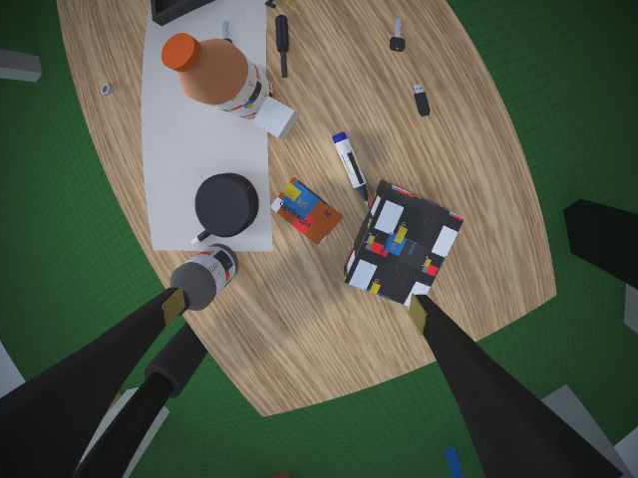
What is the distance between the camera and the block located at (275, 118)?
About 33 cm.
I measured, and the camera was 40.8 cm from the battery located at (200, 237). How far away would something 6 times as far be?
That comes to 244.8 cm.
